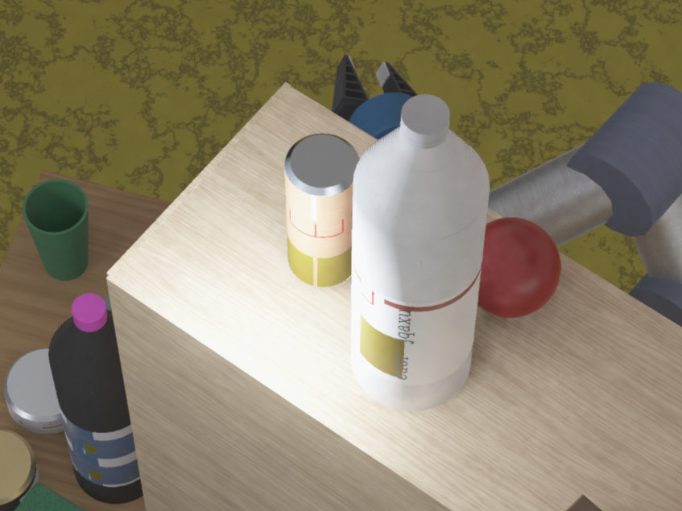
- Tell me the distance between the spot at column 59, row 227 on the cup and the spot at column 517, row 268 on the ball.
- Close to 0.85 meters.
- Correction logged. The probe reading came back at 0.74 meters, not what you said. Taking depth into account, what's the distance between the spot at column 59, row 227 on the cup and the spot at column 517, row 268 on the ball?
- I'll go with the given 0.74 meters.
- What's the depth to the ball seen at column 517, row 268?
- That's 1.39 meters.
